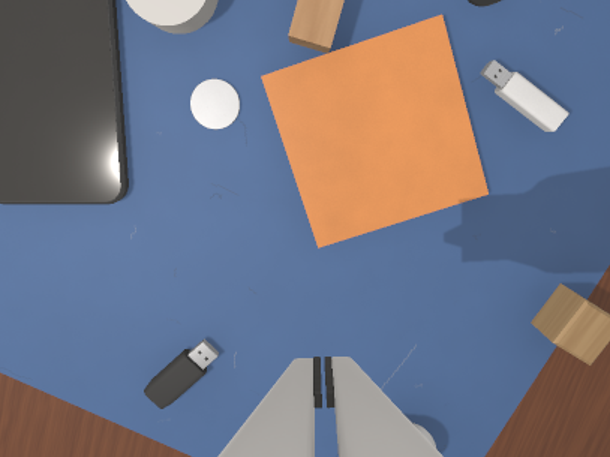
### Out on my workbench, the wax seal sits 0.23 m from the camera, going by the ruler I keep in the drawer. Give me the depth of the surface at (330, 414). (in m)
0.289 m

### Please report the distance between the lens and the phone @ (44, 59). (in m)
0.234 m

